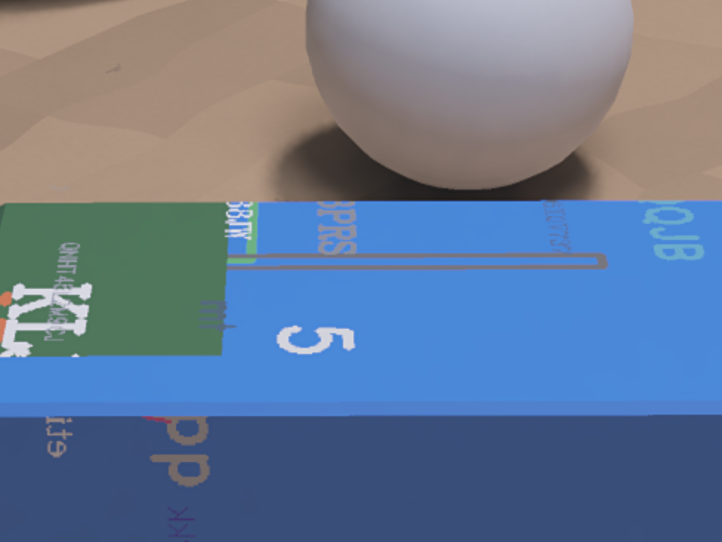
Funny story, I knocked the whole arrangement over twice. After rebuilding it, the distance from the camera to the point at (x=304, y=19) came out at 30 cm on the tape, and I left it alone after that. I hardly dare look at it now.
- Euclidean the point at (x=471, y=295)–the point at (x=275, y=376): 1.6 cm
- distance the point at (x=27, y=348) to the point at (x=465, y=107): 9.1 cm
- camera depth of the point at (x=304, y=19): 30 cm
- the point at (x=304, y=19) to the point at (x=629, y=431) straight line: 15.1 cm
